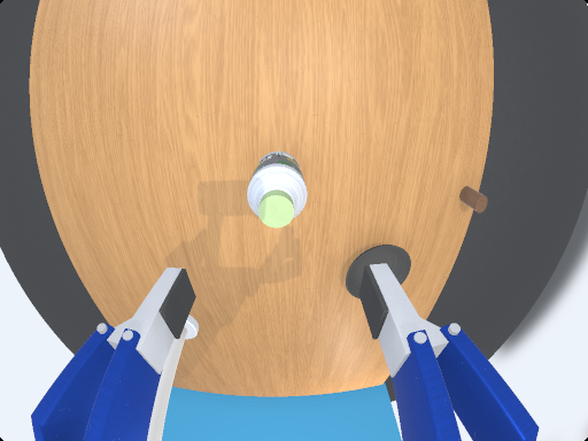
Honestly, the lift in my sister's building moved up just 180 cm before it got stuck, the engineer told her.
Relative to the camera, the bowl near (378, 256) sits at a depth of 36.8 cm.
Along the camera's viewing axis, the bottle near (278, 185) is 19.8 cm out.
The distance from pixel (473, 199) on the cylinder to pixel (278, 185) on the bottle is 32.3 cm.
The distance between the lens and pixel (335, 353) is 51.6 cm.
